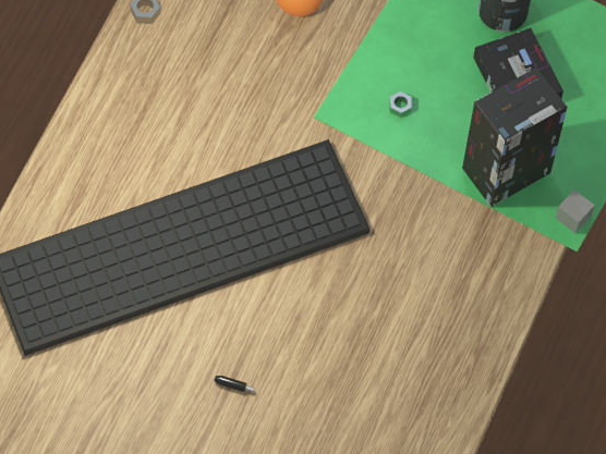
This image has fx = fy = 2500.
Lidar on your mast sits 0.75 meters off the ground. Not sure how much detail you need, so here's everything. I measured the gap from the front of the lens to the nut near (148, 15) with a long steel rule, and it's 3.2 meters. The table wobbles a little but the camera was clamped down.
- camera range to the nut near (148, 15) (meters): 3.2
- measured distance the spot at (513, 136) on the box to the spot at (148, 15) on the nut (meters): 0.53
